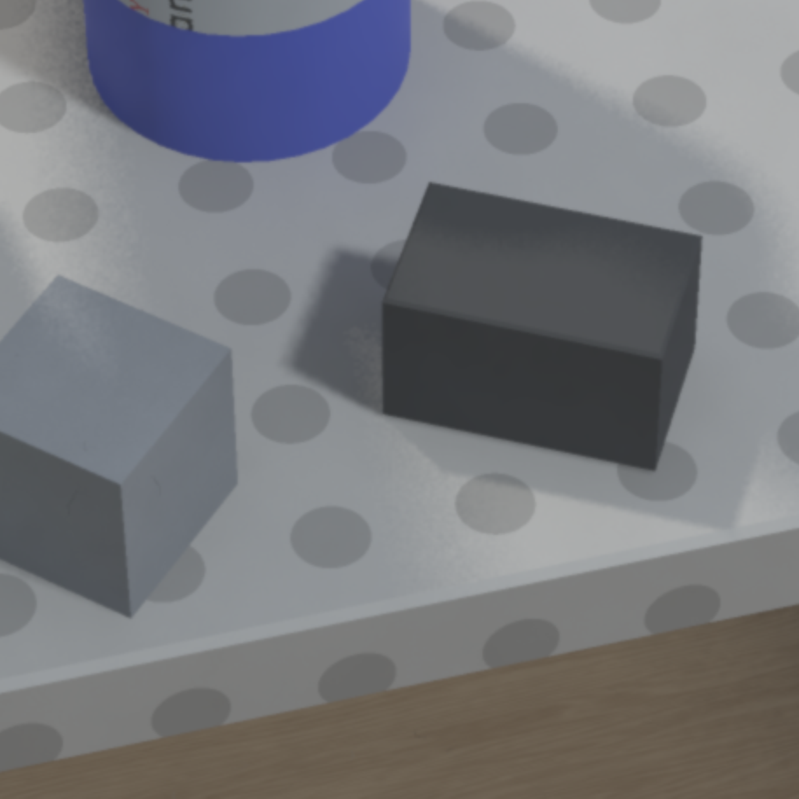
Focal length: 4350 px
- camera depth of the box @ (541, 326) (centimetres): 91.2
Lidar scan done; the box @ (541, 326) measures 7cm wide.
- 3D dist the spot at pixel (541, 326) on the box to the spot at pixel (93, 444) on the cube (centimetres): 10
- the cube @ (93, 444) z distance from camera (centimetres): 88.4
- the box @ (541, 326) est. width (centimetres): 7
